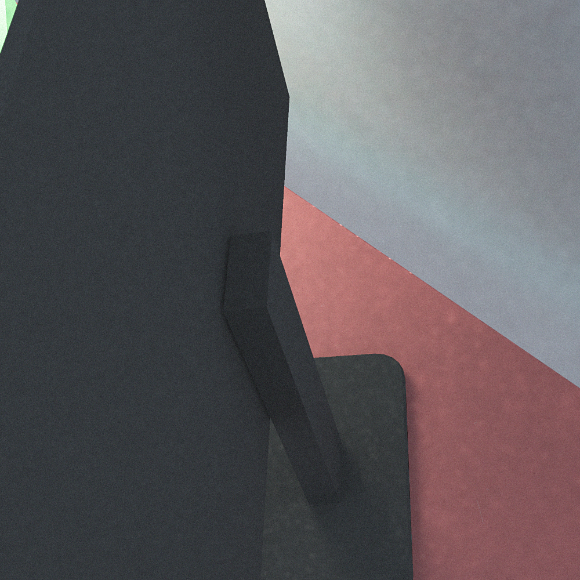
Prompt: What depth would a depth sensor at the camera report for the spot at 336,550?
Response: Roughly 0.691 m.

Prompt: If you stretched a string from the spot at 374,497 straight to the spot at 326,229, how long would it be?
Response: Roughly 0.291 m.

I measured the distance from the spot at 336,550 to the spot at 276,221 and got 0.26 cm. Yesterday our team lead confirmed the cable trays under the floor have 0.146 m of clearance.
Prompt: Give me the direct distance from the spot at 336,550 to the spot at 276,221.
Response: About 0.255 m, going by the photo. Is 0.26 cm a typo?

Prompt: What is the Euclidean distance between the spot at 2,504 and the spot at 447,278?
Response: Roughly 0.786 m.

